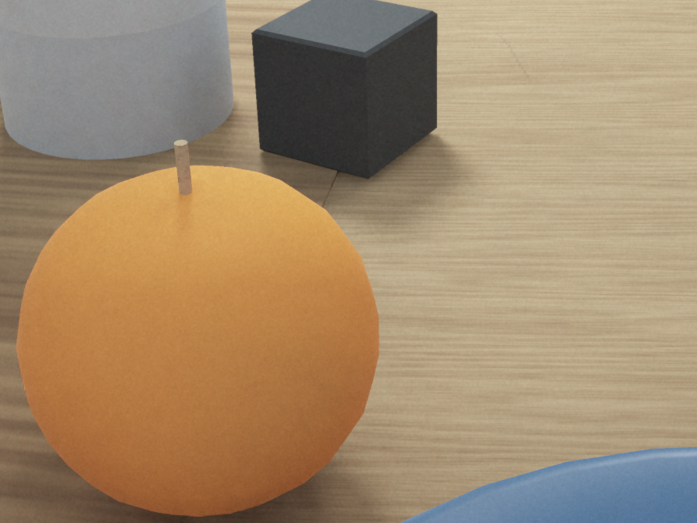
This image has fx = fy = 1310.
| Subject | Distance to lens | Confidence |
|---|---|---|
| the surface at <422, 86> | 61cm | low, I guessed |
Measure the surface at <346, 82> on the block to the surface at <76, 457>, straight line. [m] 0.166
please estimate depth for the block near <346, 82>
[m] 0.376
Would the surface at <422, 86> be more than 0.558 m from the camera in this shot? Nope
